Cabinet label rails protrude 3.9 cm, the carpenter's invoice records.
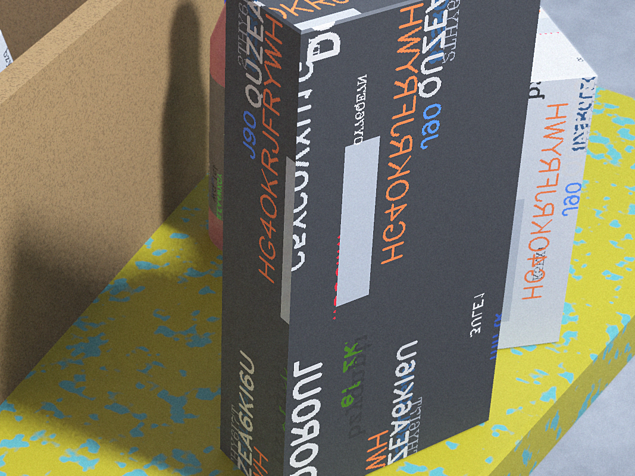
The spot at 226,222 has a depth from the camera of 56 cm.
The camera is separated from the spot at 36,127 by 61 cm.
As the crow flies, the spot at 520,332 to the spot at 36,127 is 21 cm.
